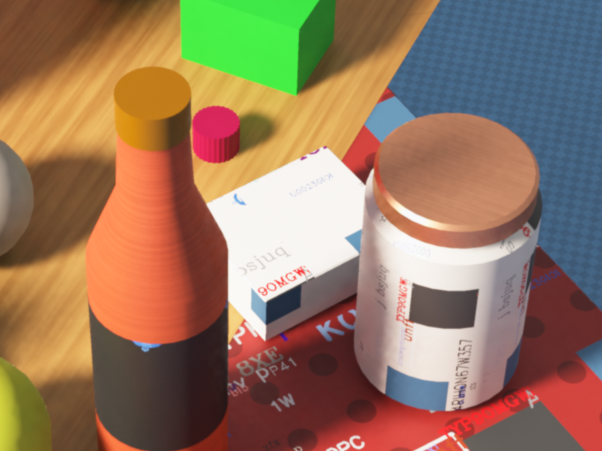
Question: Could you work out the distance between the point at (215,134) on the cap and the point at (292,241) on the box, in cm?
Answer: Straight line: 9 cm.

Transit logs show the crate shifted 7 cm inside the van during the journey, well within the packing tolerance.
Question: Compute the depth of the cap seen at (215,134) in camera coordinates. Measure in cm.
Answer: Looks like 114 cm.

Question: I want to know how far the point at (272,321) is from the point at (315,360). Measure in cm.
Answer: Estimated: 3 cm.

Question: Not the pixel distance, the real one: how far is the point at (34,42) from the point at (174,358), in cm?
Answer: It comes to 34 cm.

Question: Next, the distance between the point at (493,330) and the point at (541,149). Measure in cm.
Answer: About 123 cm.

